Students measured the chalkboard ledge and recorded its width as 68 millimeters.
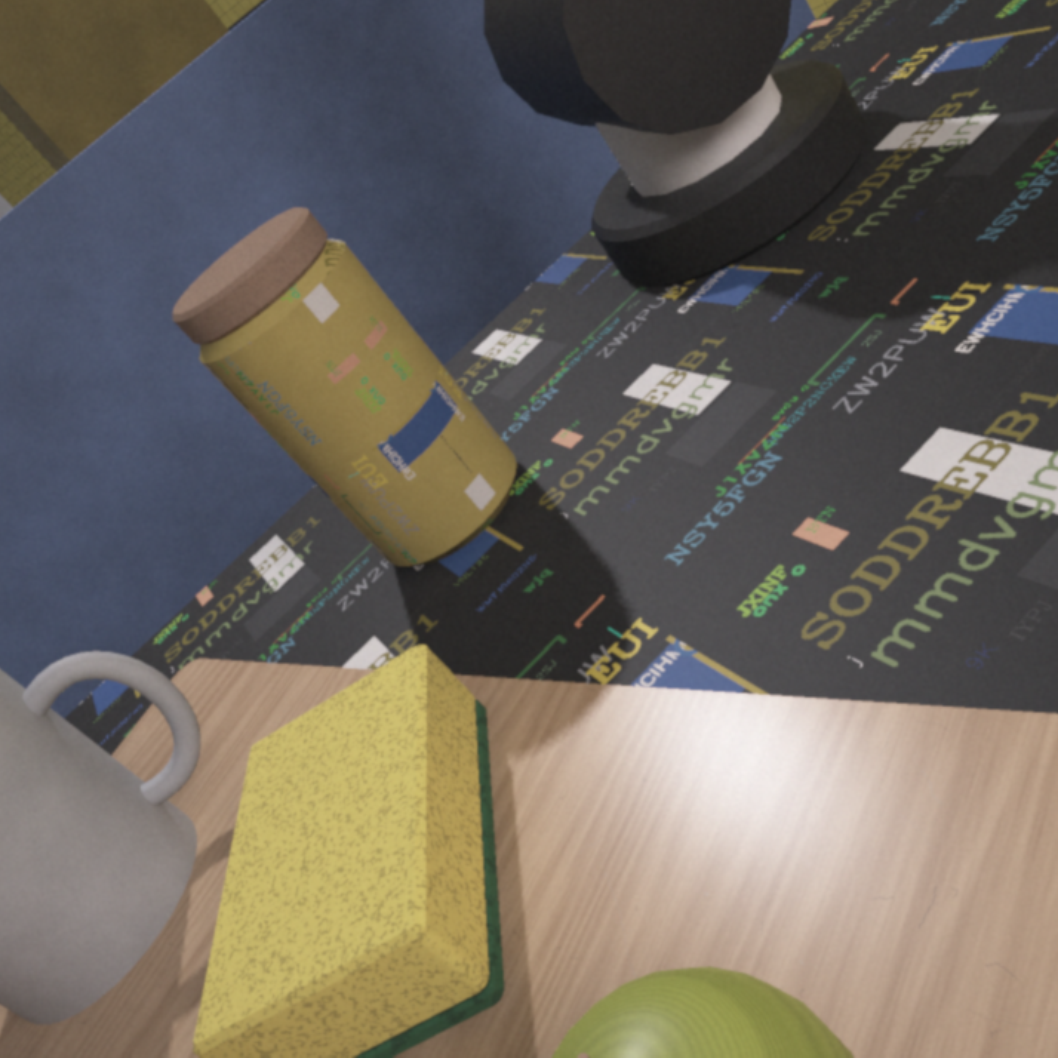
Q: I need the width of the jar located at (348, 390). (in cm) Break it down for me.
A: Distance ≈ 44.4 cm
Opposite edges: (286, 451), (418, 335)
Size in pixels = sqrt((418 - 286)^2 + (451 - 335)^2) = 176 px
Focal length ≈ 1120 px
Physical size = distance * size in pixels / focal length = 44.4 * 176 / 1120 = 7.0 cm
